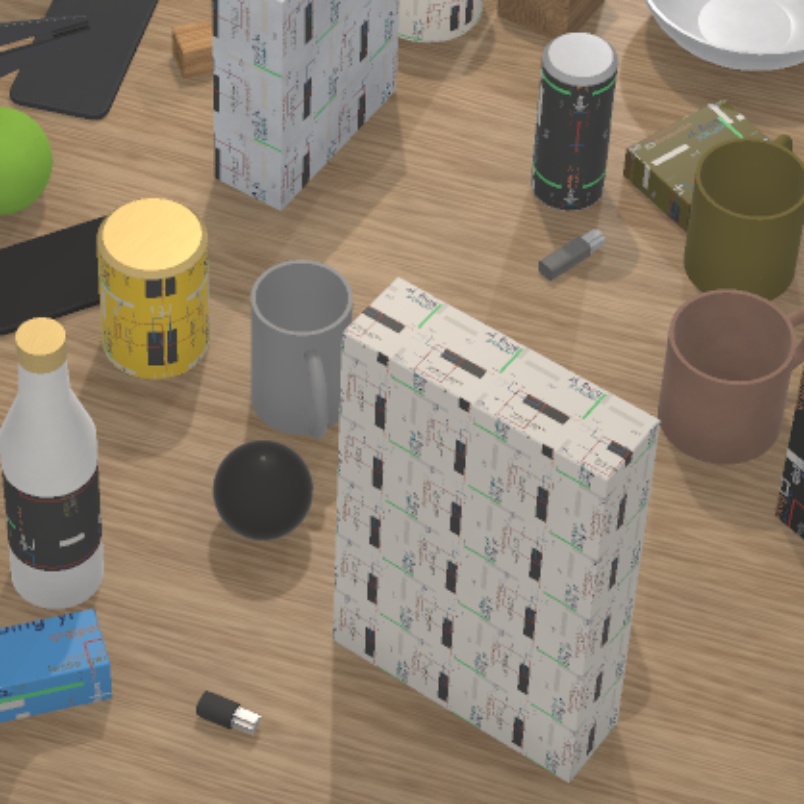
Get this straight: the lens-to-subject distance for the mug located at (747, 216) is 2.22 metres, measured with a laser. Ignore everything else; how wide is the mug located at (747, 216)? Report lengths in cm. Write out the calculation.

Depth ≈ 222.0 cm (from the question)
Opposite edges: (691, 205), (803, 221)
Size in pixels = √((803 − 691)² + (221 − 205)²) = 113 px
Focal length ≈ 3220 px
Actual size = depth × size in pixels / focal length = 222.0 × 113 / 3220 = 7.8 cm
